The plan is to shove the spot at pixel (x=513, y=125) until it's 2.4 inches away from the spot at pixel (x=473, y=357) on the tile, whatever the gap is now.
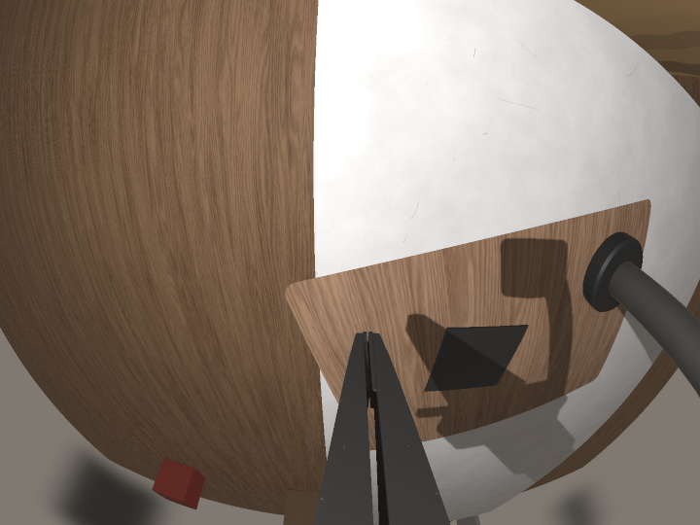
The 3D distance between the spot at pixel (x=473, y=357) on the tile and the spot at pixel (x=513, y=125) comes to 8.5 inches.
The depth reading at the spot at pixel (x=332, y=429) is 12.6 inches.
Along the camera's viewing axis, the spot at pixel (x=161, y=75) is 23.9 inches out.
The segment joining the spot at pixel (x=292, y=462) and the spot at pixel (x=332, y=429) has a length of 75.6 inches.
